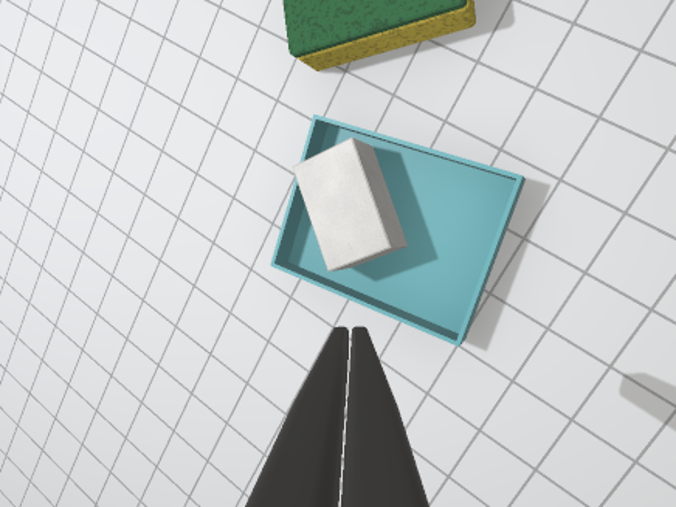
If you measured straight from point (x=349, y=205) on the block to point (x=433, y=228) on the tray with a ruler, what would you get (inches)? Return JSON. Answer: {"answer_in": 2}
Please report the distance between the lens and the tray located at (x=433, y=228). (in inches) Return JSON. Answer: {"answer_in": 11}
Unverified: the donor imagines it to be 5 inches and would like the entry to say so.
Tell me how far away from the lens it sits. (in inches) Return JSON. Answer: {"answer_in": 11}
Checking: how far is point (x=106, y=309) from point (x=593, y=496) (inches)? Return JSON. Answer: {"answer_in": 13}
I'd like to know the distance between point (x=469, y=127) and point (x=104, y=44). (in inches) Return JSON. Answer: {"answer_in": 11}
